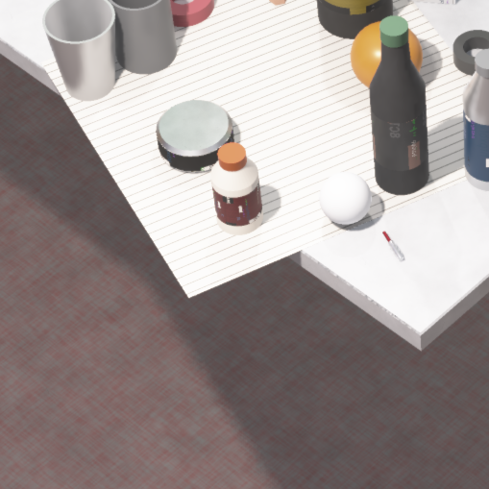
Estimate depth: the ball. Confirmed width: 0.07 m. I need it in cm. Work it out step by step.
Actual size = 7.0 cm, as given
Edge pixels: (327, 180), (363, 216)
Apparent size = sqrt((363 - 327)**2 + (216 - 180)**2) = 51 px
Focal length ~ 2660 px
Depth = focal length * actual size / apparent size = 2660 * 7.0 / 51 = 365.1 cm
